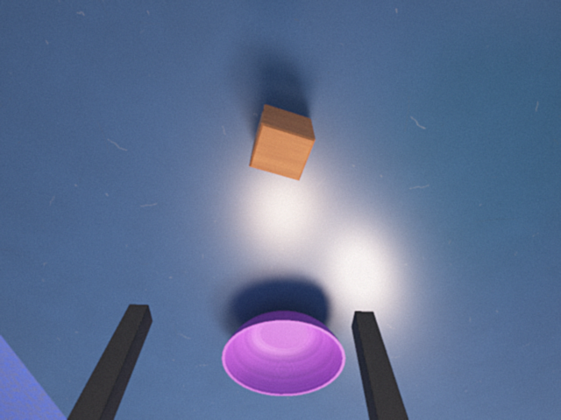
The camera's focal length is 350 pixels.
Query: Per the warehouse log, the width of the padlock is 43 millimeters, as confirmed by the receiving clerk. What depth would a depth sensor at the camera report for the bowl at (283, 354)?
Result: 471 millimeters
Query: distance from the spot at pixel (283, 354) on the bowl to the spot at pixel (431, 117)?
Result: 348 millimeters
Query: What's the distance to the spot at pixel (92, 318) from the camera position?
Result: 442 millimeters
